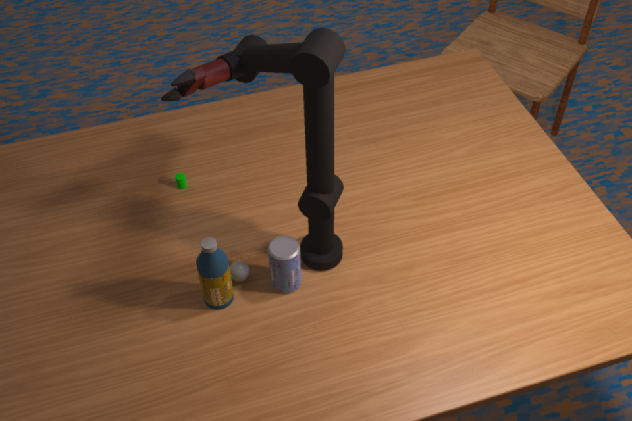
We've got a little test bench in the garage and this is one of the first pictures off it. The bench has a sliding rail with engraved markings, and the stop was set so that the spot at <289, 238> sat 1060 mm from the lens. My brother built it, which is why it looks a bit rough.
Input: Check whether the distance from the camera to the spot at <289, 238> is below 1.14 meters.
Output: Yes
